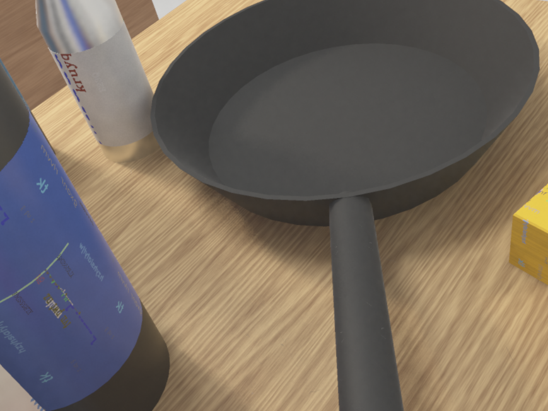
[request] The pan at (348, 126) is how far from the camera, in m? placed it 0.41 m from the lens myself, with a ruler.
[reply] 0.41 m
